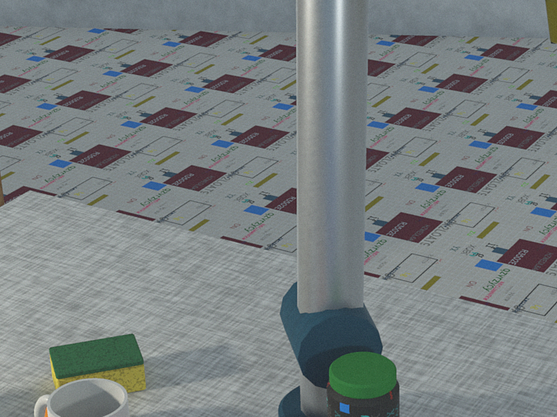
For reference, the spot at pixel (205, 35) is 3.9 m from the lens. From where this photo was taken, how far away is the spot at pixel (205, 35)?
3.9 m.

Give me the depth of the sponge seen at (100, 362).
1.28 m.

